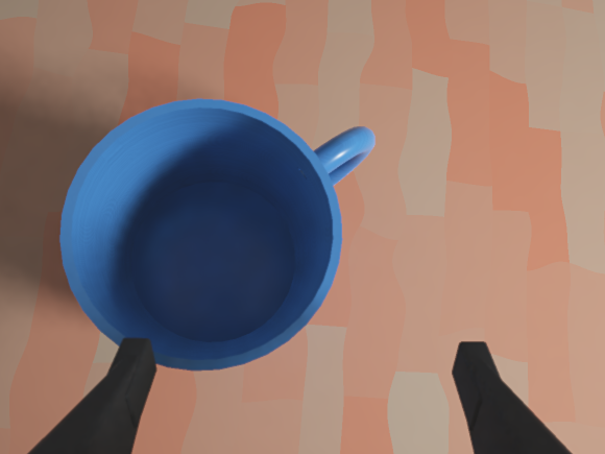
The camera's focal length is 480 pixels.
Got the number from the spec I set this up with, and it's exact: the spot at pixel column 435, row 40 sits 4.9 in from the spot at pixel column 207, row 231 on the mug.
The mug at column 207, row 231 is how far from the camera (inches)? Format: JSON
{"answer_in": 6.7}
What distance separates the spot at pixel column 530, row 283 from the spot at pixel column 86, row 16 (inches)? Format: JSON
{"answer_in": 7.8}
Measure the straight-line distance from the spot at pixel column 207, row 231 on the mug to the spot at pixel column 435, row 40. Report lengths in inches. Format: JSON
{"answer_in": 4.9}
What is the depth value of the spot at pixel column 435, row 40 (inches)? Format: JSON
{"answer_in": 7.9}
